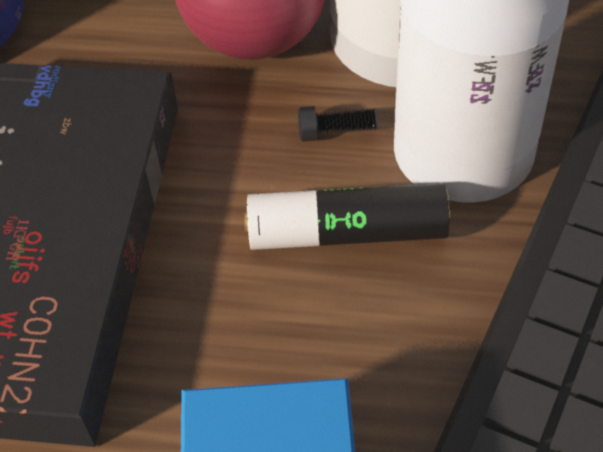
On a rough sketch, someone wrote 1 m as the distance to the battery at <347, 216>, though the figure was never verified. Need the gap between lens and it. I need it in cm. 33.2 centimeters
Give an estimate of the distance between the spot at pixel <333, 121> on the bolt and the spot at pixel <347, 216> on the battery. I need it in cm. 4.9 centimeters
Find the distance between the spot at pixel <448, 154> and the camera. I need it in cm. 33.6 centimeters
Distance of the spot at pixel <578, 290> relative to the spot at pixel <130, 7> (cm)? 21.6 centimeters
